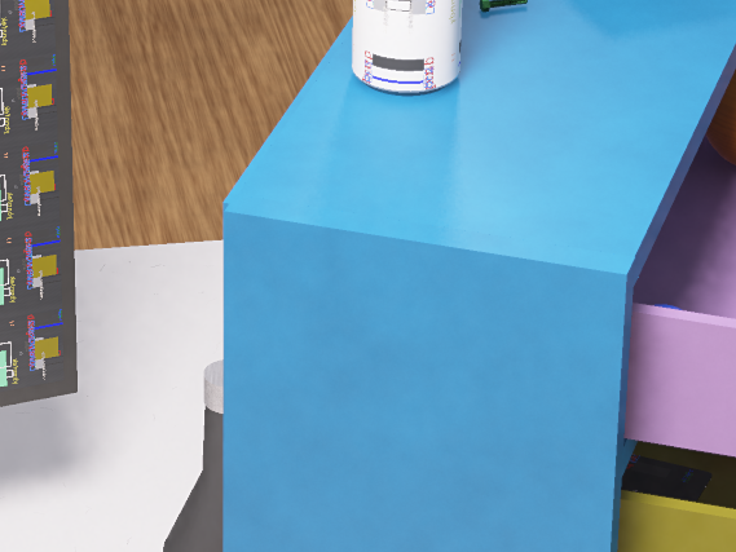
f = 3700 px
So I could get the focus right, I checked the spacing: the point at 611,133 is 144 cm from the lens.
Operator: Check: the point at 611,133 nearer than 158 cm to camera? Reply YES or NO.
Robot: YES
